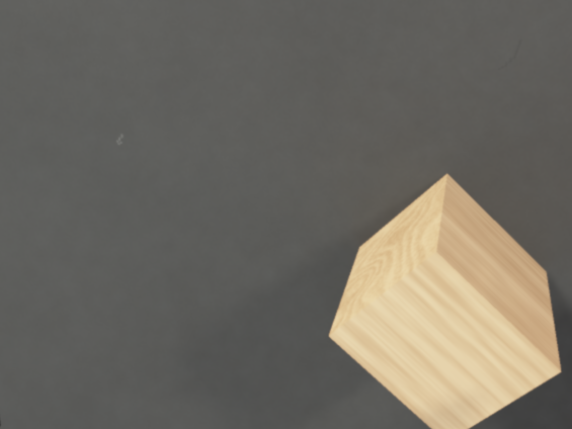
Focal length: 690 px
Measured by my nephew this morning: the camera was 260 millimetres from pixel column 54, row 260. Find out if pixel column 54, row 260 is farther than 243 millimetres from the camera yes
